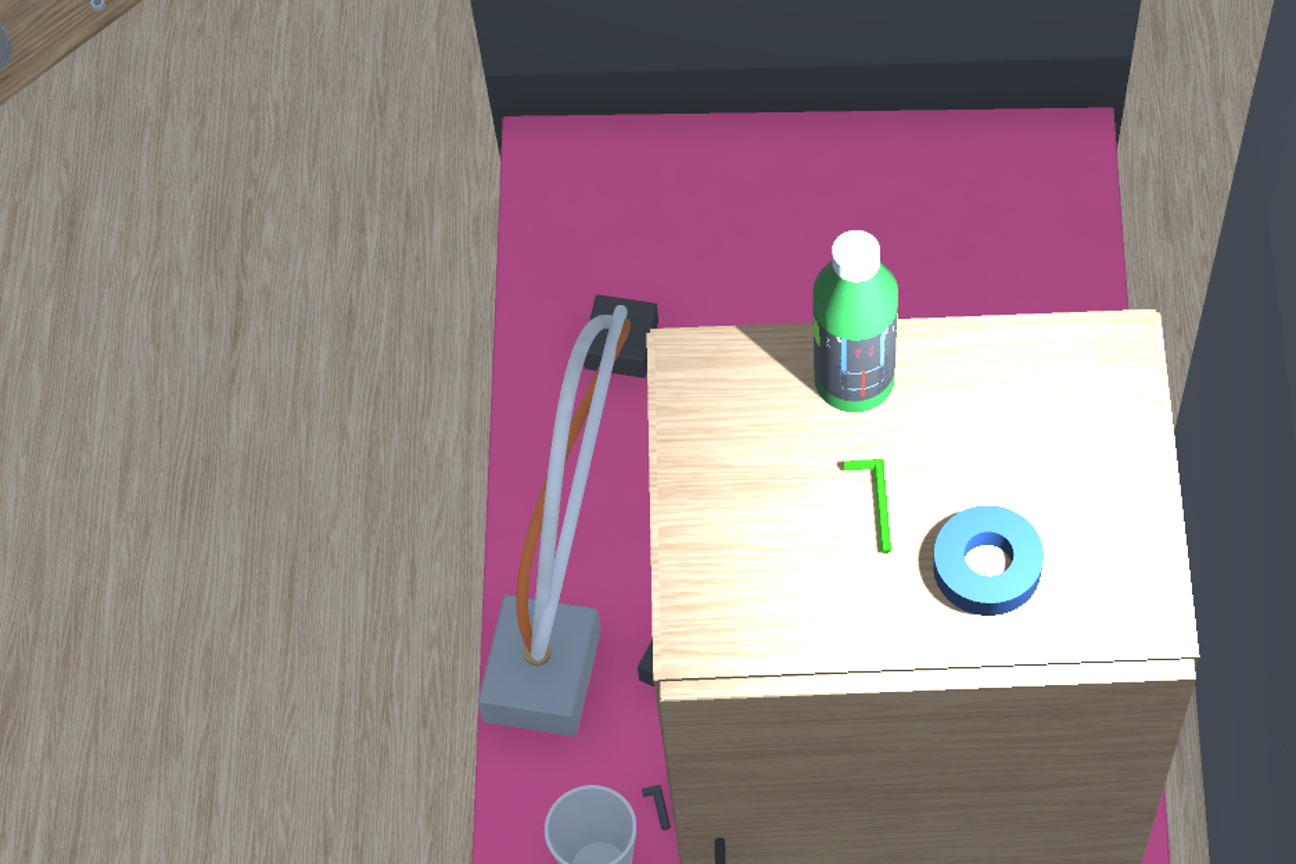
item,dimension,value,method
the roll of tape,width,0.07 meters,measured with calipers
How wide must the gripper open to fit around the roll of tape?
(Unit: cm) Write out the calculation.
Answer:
Physical span ≈ 7.0 cm (from the question)
No estimate is needed, so the answer is 7.0 cm.
